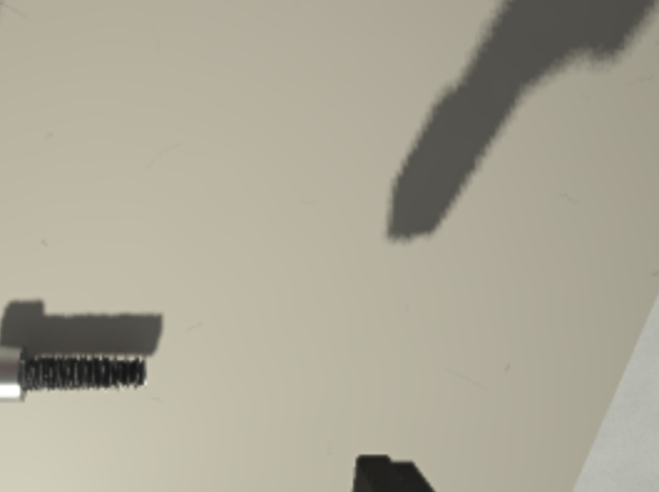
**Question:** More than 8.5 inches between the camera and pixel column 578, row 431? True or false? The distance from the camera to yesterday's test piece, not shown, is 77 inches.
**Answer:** False.

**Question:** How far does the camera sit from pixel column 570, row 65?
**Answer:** 5.8 inches.

